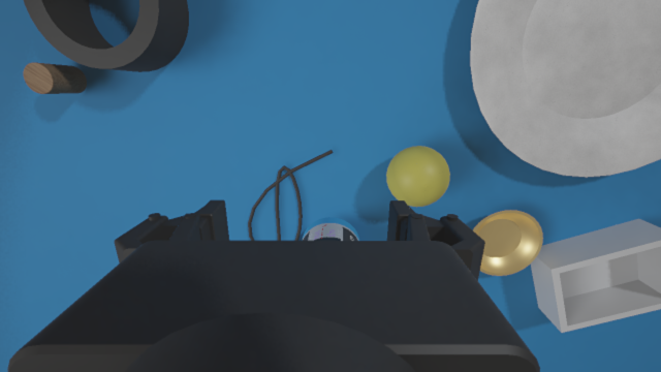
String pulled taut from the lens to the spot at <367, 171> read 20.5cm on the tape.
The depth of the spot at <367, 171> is 20.5cm.
